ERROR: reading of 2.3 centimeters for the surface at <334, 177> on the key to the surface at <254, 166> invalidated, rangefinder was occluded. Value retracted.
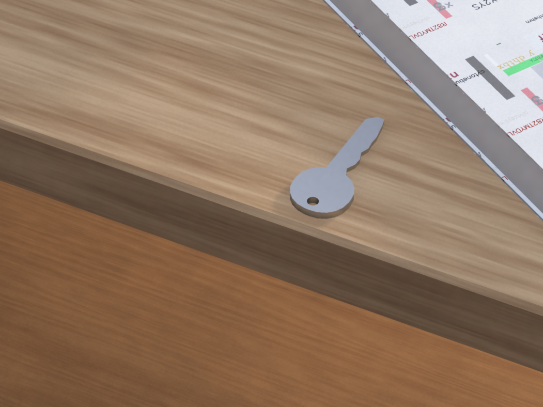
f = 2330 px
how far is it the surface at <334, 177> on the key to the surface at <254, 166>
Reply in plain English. 2.8 centimeters
